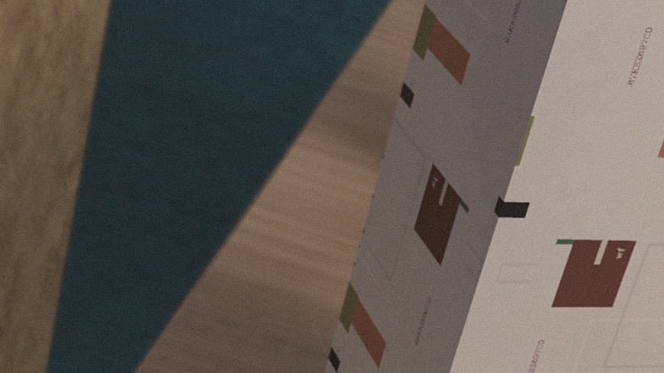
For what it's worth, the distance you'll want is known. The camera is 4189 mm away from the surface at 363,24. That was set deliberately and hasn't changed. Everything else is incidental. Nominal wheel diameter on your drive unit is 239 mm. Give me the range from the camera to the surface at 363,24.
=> 4189 mm
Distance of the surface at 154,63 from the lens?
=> 3631 mm
